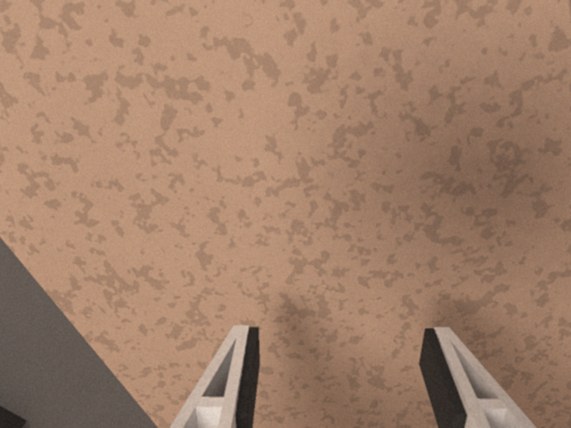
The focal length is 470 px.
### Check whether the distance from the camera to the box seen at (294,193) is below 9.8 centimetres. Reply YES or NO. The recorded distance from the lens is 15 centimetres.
NO.

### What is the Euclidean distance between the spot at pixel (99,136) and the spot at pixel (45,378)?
Straight line: 22.8 centimetres.

